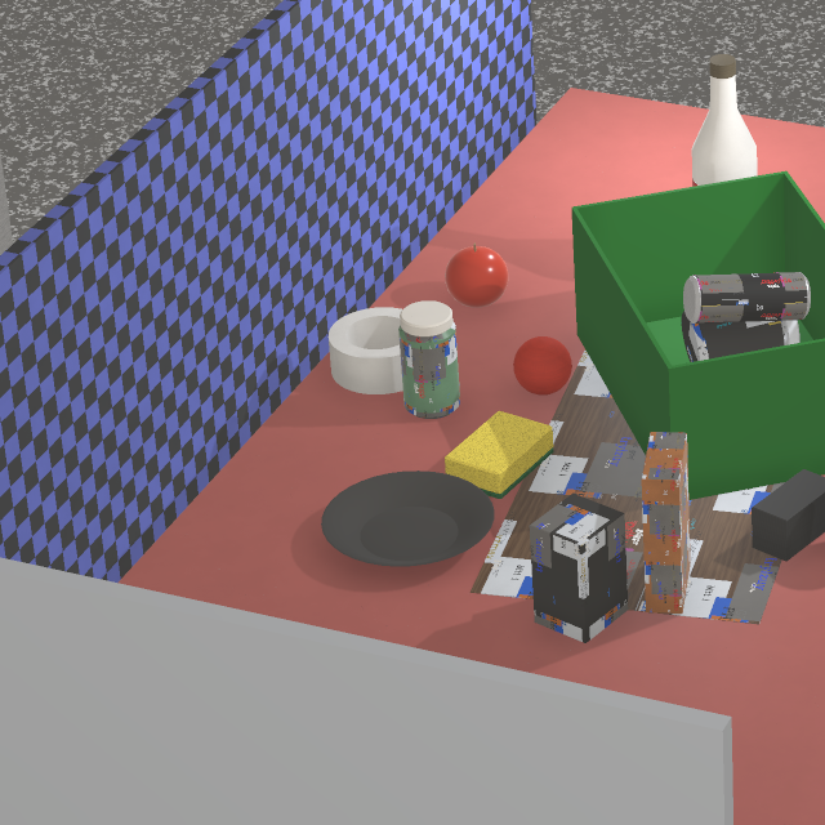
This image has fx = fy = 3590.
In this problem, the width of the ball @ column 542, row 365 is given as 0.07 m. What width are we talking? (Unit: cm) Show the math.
Physical size = 7.0 cm (given)
There's nothing to calculate: the width is 7.0 cm.
